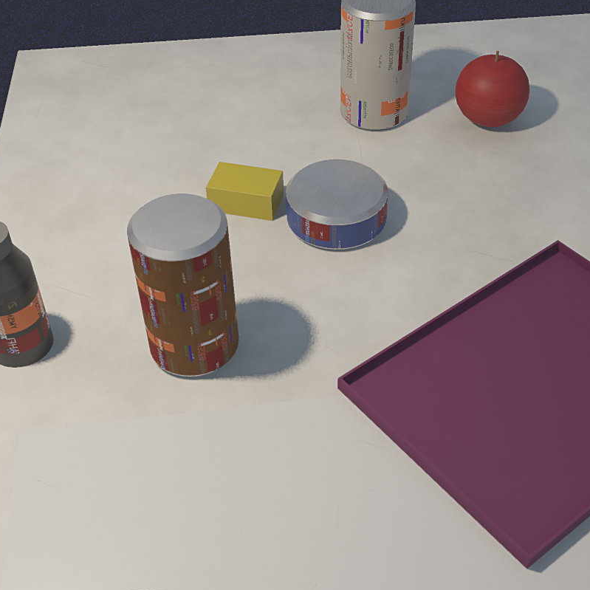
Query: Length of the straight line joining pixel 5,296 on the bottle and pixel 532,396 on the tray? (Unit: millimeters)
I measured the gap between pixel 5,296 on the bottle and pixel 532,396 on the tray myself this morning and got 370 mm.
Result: 370 mm.
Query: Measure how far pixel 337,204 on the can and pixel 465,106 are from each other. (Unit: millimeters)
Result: 192 mm.
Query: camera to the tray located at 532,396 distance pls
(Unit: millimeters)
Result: 660 mm.
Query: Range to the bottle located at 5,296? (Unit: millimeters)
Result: 647 mm.
